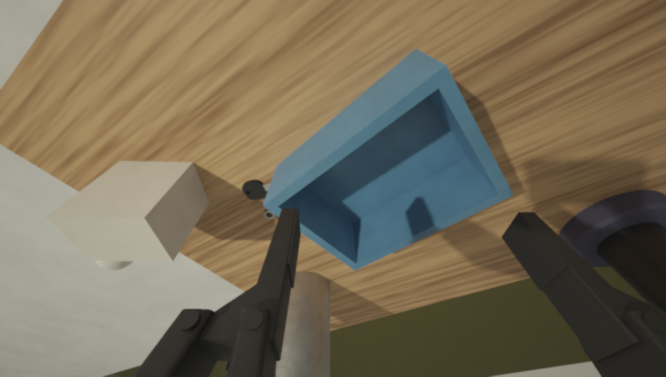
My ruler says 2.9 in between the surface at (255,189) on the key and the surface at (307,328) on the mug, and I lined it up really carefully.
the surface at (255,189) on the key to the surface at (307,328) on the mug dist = 2.9 in
